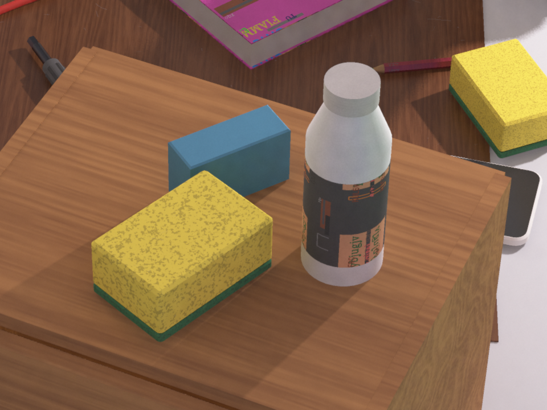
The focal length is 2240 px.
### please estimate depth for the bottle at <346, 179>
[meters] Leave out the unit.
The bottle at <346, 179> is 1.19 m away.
1.19

